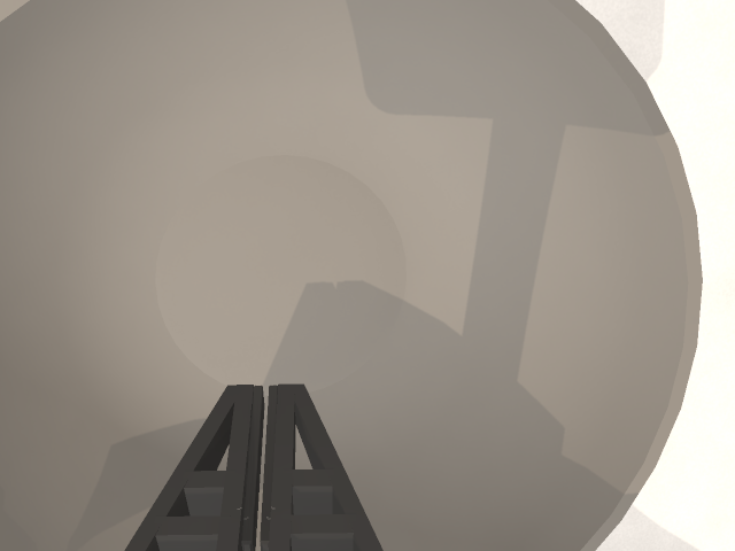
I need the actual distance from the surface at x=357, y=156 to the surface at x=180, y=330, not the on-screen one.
They're about 6.2 centimeters apart.
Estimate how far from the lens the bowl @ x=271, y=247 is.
Its depth is about 18.3 centimeters.
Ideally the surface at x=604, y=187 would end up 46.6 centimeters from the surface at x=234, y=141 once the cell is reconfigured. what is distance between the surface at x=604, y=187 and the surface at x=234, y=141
They're about 8.3 centimeters apart.
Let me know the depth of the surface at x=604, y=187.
Somewhere near 15.9 centimeters.
